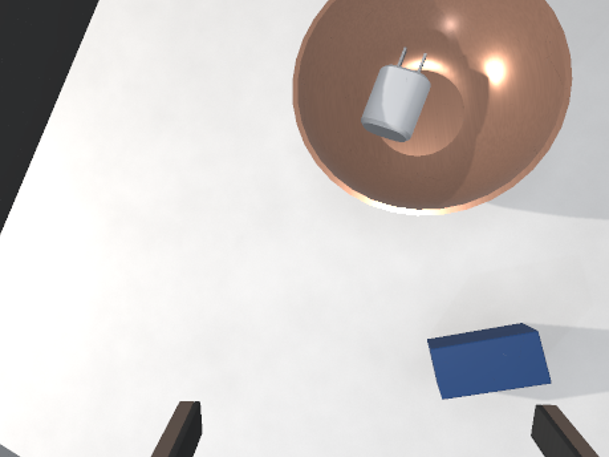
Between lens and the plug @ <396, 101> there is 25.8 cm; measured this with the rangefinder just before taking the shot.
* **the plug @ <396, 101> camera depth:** 25.8 cm.
